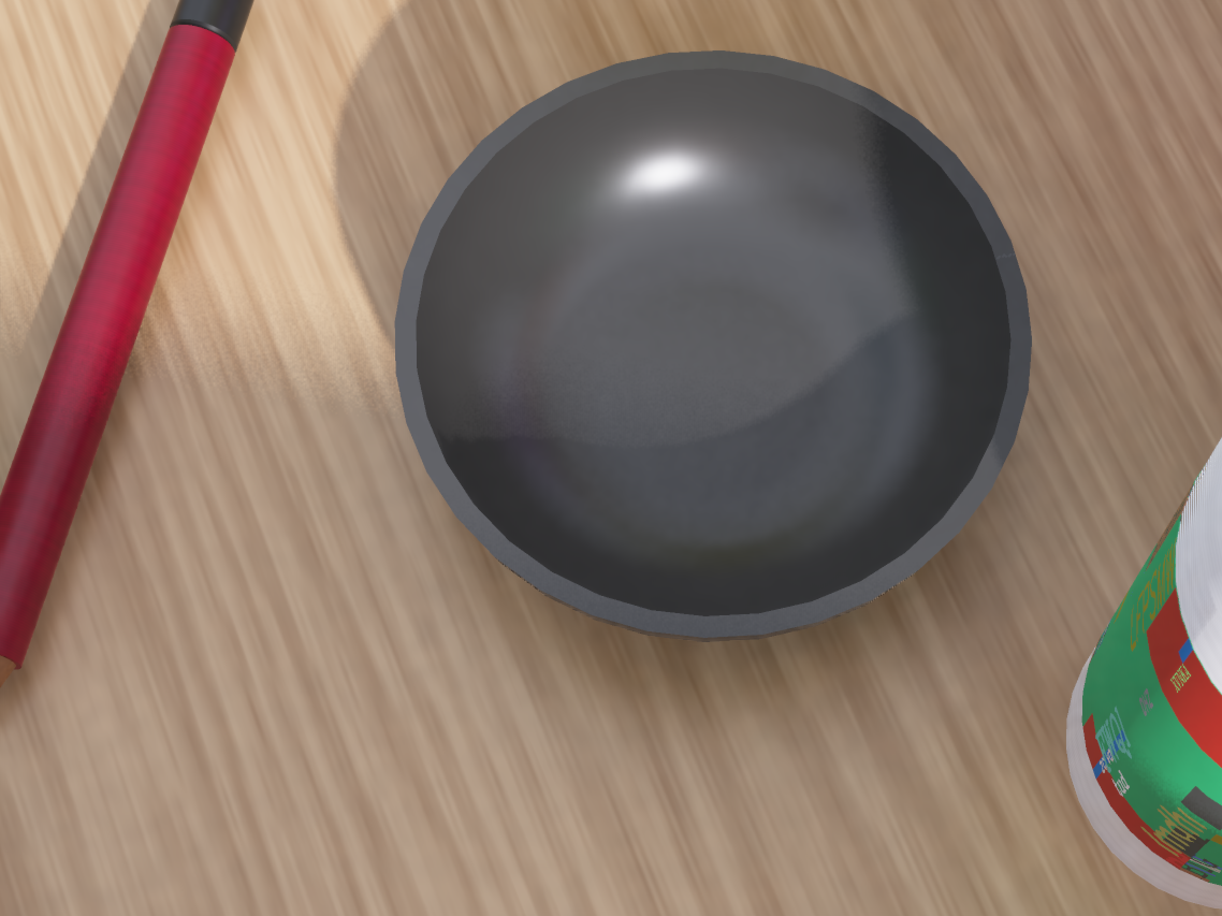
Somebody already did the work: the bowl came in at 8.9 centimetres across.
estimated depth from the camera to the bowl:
36 centimetres.
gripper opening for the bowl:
8.9 centimetres.
